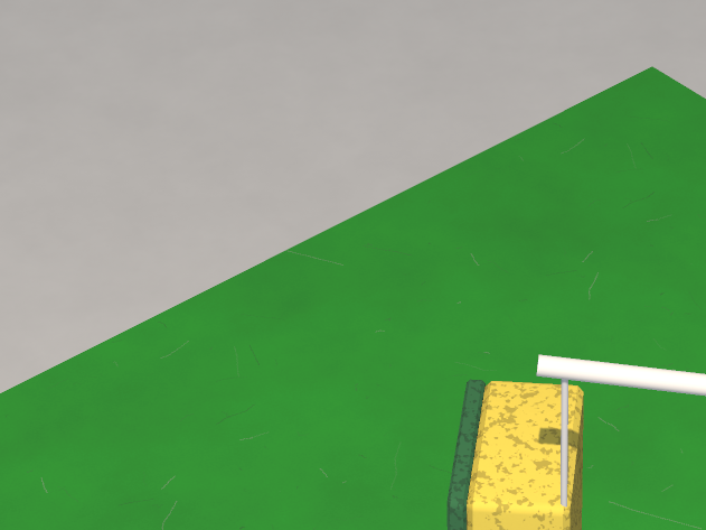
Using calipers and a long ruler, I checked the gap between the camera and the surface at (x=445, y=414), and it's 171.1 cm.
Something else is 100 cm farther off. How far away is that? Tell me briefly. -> Going by the figure you gave, it's 271.1 cm.
